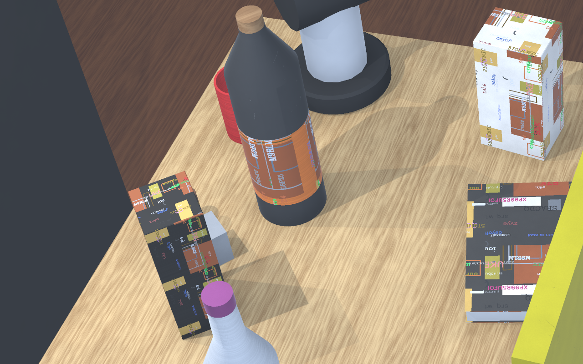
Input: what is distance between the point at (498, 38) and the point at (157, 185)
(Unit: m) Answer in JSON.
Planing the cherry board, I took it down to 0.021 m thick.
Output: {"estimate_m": 0.445}
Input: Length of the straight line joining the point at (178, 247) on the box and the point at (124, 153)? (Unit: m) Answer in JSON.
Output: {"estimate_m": 1.254}
